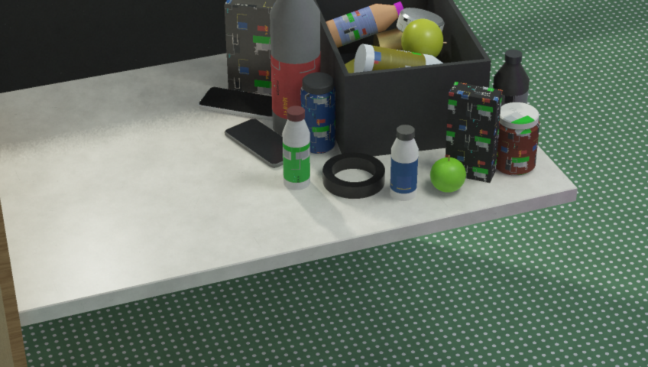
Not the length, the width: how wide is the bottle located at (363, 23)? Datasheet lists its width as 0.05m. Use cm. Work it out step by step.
Actual span = 5.0 cm (given)
So the width is 5.0 cm.
